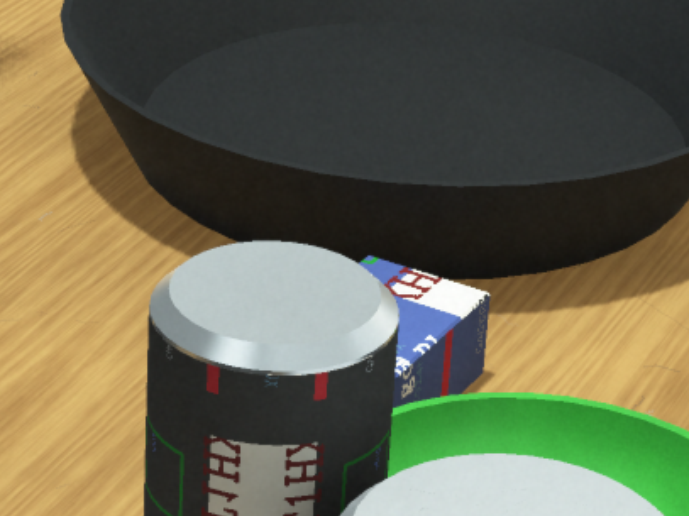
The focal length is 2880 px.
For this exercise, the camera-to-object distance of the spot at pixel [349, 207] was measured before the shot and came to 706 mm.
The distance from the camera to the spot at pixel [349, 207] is 706 mm.
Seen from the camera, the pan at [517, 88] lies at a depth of 825 mm.
